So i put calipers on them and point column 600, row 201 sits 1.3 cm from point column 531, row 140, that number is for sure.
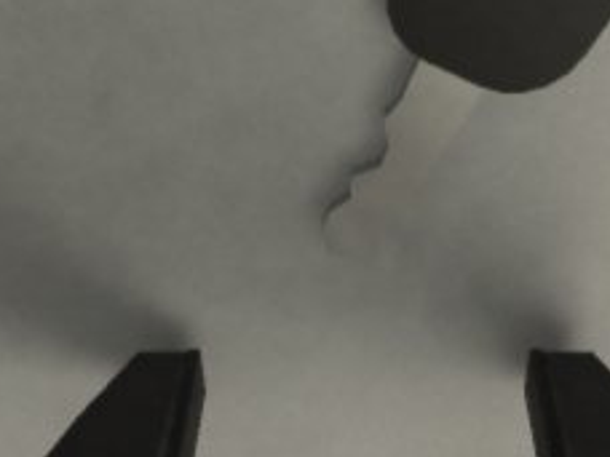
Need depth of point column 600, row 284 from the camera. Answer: Point column 600, row 284 is at a depth of 12.6 cm.
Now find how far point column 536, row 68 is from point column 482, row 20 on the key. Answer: The segment joining point column 482, row 20 on the key and point column 536, row 68 has a length of 0.8 cm.
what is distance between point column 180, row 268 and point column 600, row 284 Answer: Measured in 3D, the distance from point column 180, row 268 to point column 600, row 284 is 5.5 cm.
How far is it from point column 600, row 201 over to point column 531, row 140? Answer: The Euclidean distance from point column 600, row 201 to point column 531, row 140 measures 1.3 cm.
